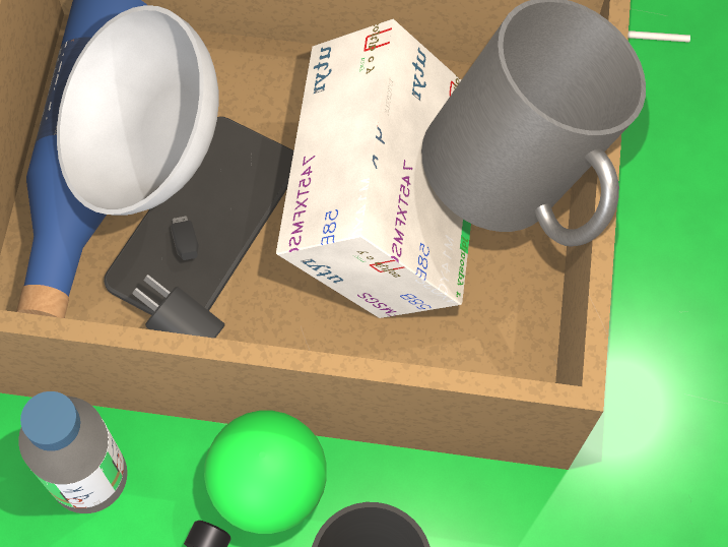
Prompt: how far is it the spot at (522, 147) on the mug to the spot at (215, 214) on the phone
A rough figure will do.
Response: Straight line: 24 centimetres.

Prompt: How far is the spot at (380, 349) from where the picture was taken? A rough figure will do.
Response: Estimated at 84 centimetres.

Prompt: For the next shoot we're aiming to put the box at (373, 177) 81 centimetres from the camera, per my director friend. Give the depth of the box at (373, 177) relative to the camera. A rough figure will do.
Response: The depth is 76 centimetres.

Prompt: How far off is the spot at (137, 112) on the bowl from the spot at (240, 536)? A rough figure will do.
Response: Somewhere around 28 centimetres.

